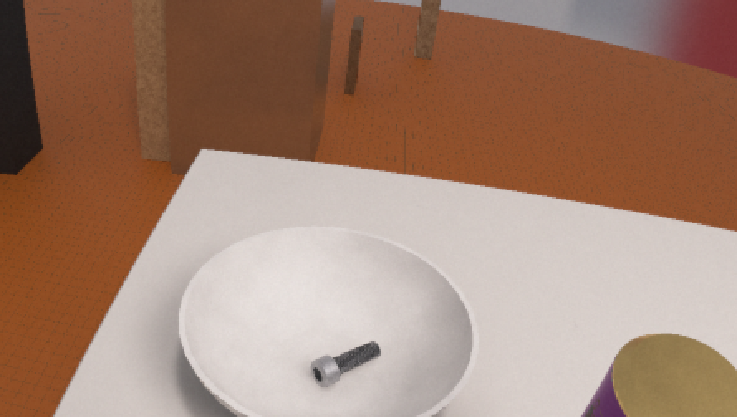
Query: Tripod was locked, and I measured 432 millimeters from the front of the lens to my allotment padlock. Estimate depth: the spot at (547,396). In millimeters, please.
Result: 327
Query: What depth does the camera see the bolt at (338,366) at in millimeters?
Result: 307
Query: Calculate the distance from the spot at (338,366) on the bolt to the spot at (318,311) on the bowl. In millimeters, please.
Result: 52
